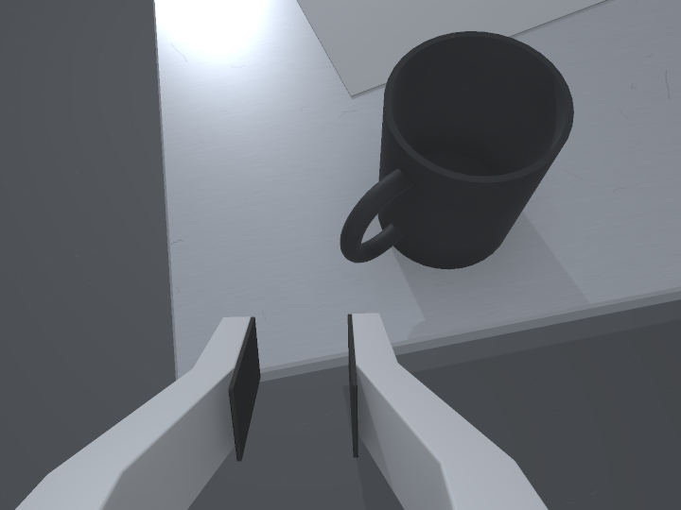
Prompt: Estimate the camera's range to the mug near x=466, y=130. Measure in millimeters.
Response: About 287 mm.

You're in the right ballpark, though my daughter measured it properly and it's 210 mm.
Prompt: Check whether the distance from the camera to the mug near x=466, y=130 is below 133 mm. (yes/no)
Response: No.

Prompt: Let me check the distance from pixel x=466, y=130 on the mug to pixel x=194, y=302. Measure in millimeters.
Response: About 133 mm.

